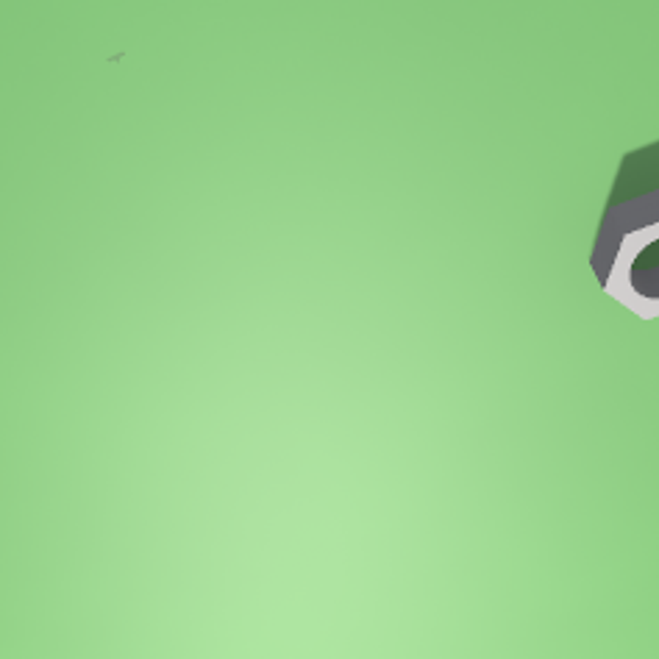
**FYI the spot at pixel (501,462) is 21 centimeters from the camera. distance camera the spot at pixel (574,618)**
24.3 centimeters

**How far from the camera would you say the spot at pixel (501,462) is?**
21 centimeters

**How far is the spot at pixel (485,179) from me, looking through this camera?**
17.1 centimeters

